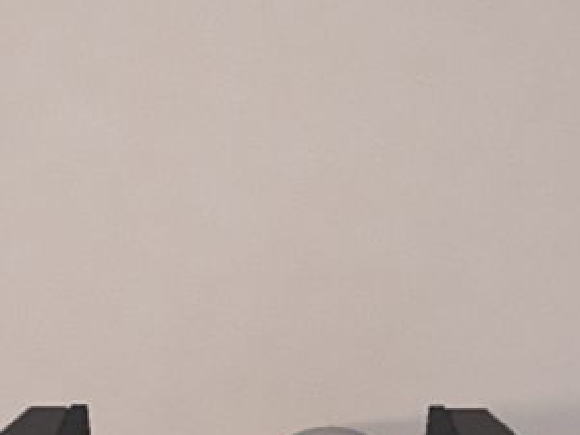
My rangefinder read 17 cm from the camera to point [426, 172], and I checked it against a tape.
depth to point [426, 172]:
17 cm
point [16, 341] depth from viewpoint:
16.5 cm
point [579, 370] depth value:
17.4 cm
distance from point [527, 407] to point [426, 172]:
5.6 cm
